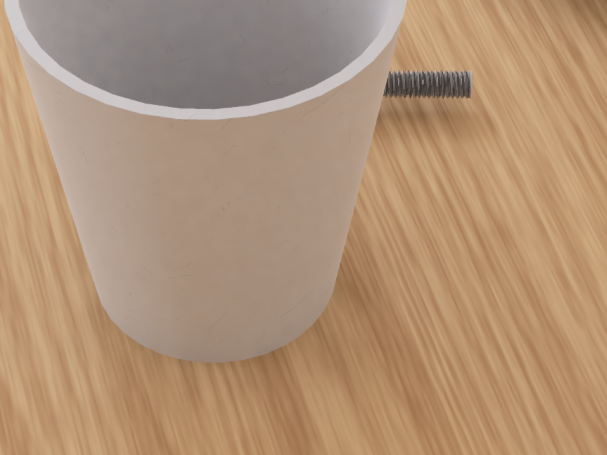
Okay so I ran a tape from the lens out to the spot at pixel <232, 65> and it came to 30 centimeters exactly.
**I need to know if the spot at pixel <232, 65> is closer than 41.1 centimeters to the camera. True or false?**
True

